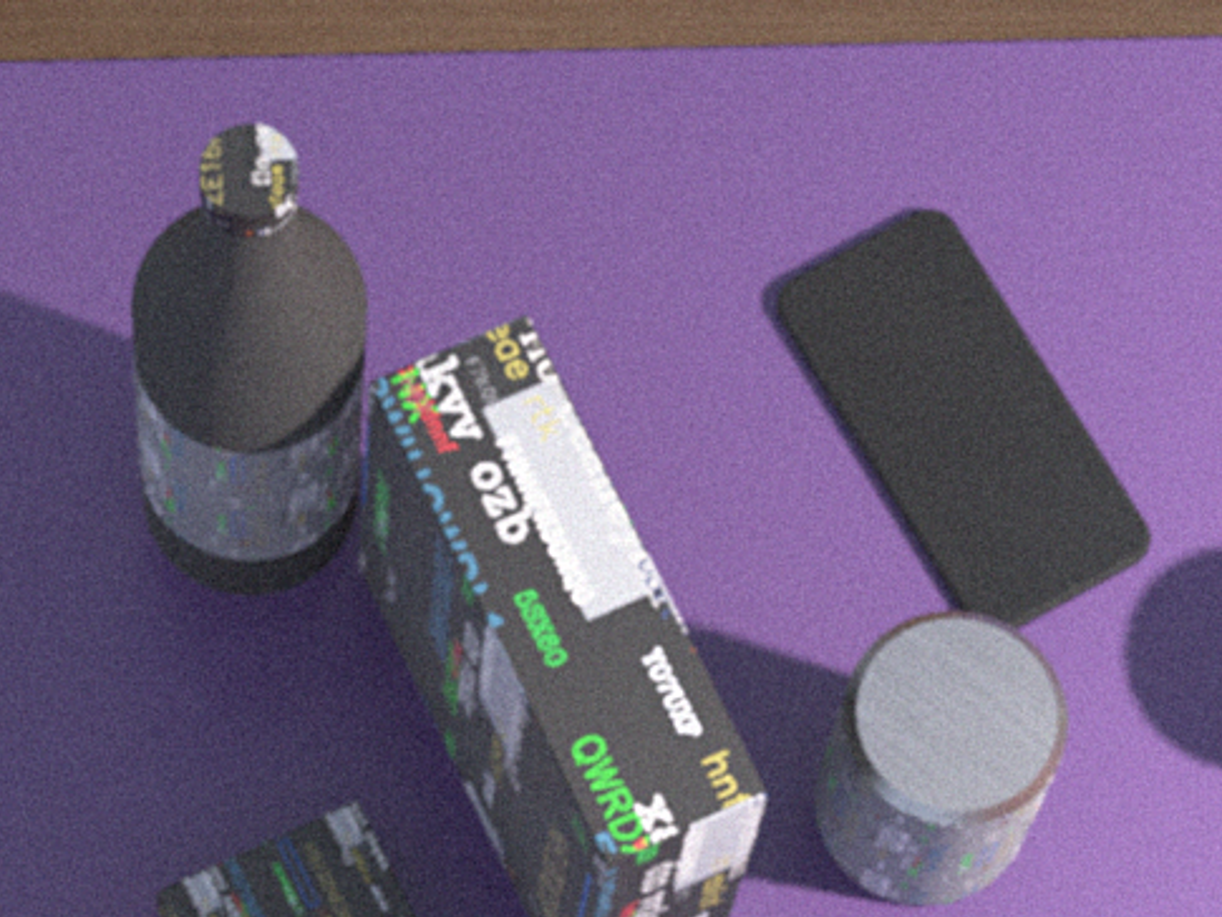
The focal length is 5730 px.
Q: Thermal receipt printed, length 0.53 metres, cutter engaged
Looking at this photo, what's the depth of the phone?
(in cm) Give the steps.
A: Physical size ≈ 7.2 cm
Edge pixels: (878, 474), (1047, 369)
Size in pixels = √((1047 - 878)² + (474 - 369)²) = 199 px
Distance = focal length × physical size / size in pixels = 5730 × 7.2 / 199 = 207.3 cm
